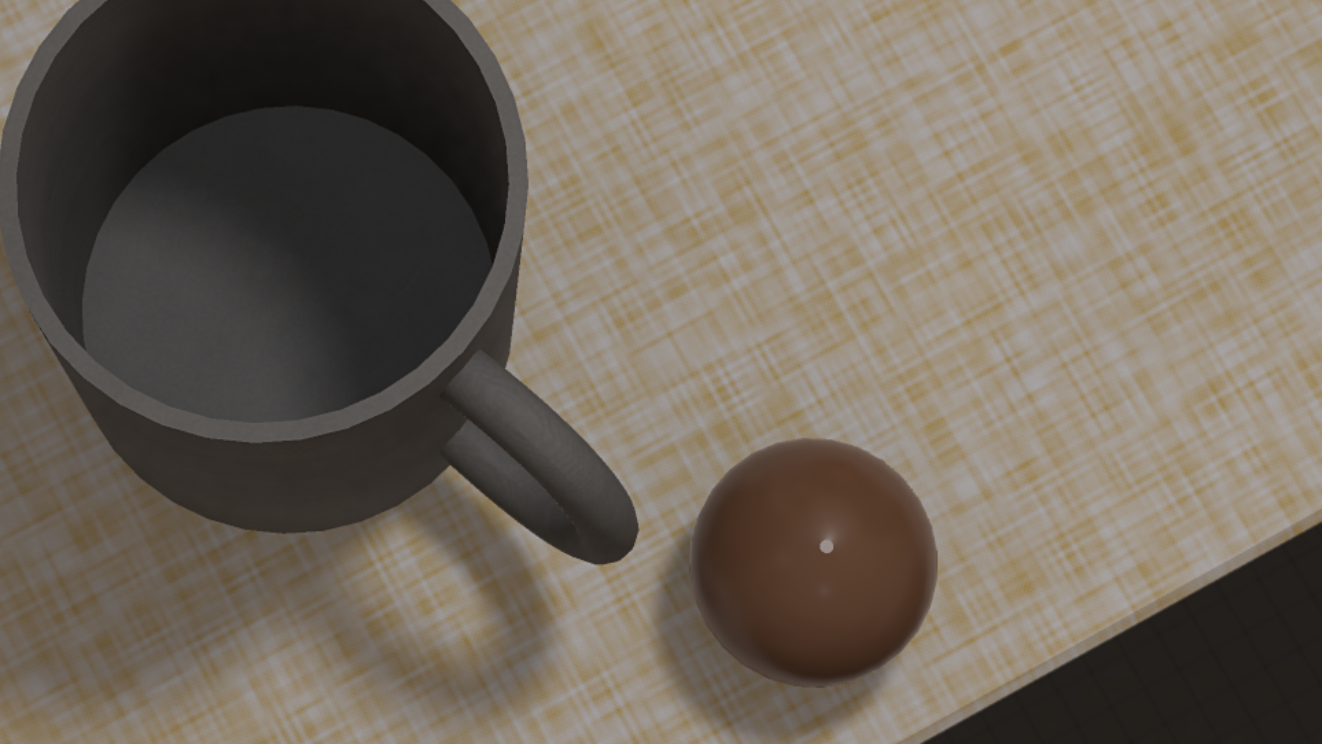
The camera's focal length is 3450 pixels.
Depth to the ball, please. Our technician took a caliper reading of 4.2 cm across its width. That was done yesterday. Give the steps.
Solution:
Physical span ≈ 4.2 cm, as given
Edges: (718, 481), (907, 643)
Apparent span = sqrt((907 - 718)^2 + (643 - 481)^2) = 249 px
Depth = focal length * physical span / apparent span = 3450 * 4.2 / 249 = 58.2 cm
